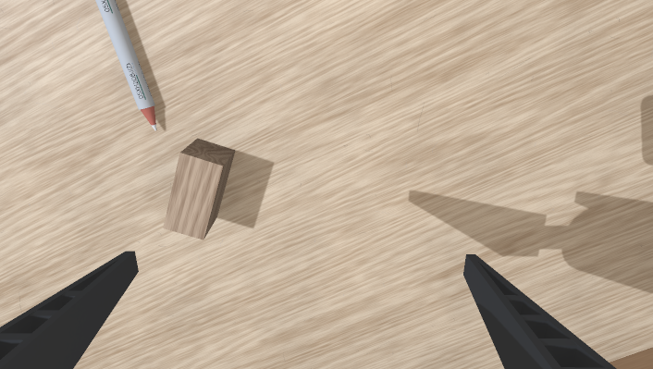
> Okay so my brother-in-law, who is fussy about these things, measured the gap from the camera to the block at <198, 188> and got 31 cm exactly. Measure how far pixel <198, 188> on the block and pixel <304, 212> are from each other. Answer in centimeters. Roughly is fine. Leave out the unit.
10
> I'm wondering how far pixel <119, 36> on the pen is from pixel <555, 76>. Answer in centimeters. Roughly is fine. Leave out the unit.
34
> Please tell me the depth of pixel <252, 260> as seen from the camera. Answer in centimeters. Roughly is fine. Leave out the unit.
38
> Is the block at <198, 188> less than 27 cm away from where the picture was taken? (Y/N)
N
